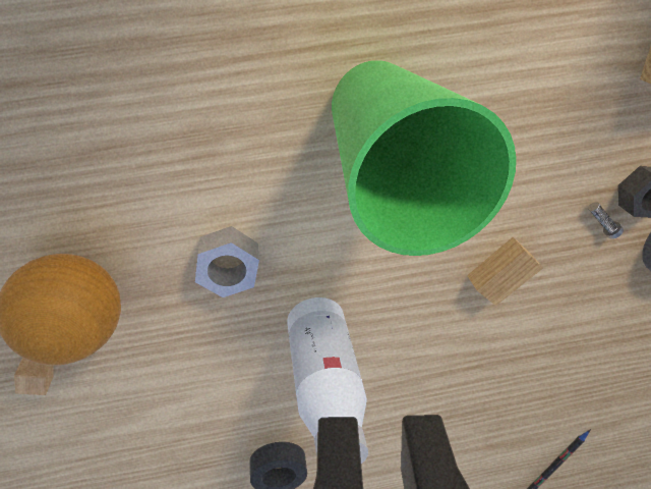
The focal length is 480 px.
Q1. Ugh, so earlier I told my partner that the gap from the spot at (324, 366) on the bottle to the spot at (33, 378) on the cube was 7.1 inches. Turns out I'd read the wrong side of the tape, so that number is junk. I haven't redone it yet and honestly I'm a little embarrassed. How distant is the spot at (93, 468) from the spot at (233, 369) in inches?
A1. Straight line: 6.8 inches.

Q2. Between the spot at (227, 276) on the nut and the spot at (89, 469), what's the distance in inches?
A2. I'd say 10 inches.

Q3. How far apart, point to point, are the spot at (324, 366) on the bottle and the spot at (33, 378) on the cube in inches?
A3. It comes to 8.2 inches.

